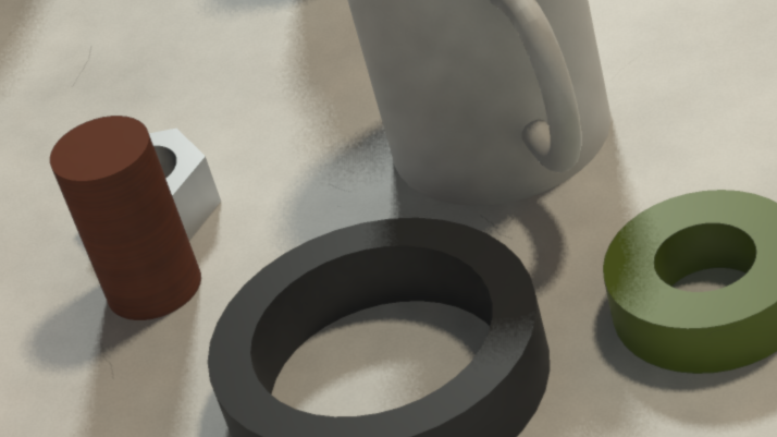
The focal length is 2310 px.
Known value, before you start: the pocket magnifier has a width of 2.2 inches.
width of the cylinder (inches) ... 1.2
